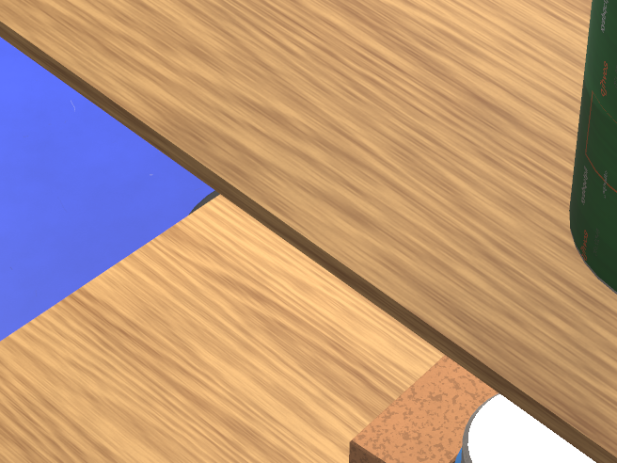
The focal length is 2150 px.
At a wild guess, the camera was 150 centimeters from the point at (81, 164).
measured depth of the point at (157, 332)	94.3 centimeters.
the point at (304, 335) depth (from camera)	94.1 centimeters.
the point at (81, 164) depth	145.2 centimeters.
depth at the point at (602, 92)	52.3 centimeters.
